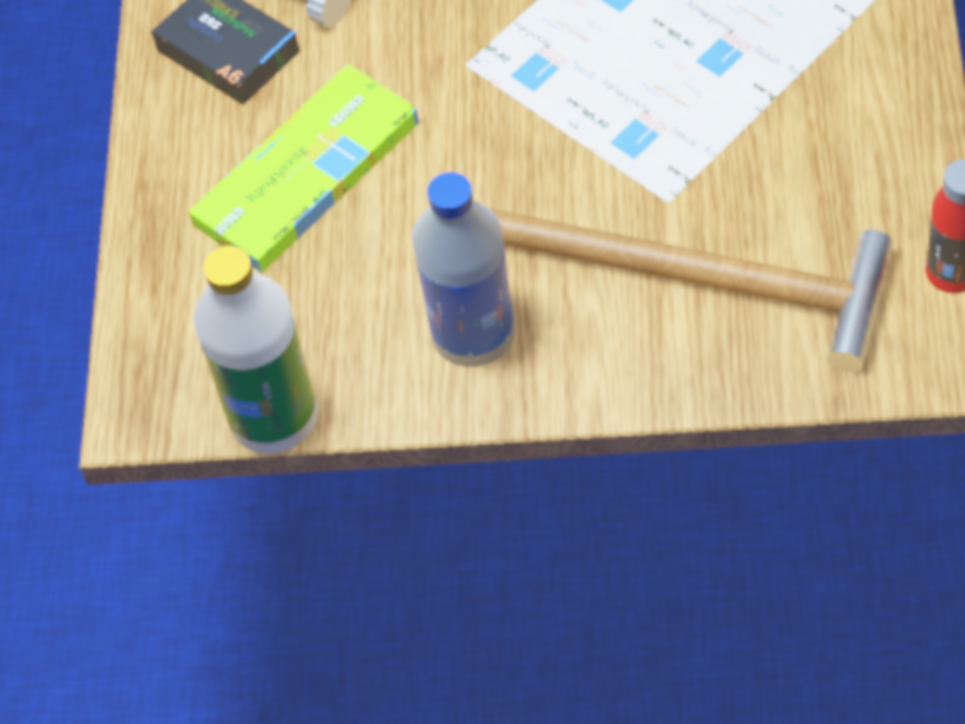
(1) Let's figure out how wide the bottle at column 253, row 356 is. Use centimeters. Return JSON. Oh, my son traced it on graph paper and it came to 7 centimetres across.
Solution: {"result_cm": 7}
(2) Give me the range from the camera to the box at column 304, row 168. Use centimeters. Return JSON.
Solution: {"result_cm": 210}
